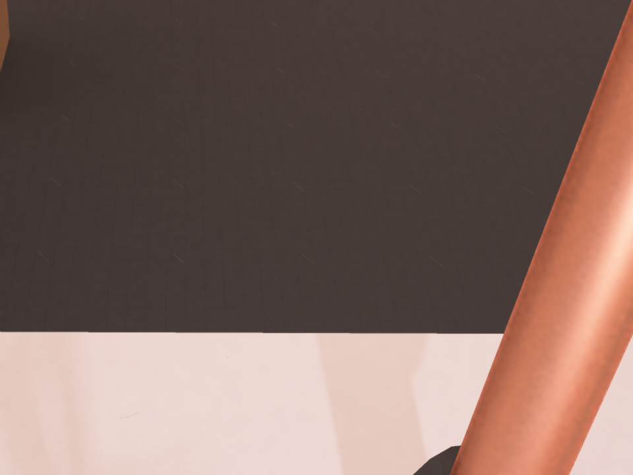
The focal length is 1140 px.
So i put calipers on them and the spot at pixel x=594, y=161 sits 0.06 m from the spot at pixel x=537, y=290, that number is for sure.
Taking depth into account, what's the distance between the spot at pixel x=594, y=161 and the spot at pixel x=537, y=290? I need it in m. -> I'll go with the given 0.06 m.
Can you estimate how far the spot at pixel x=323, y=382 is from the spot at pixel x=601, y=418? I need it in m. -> 0.2 m
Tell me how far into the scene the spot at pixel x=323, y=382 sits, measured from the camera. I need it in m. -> The camera is 0.81 m from the spot at pixel x=323, y=382.
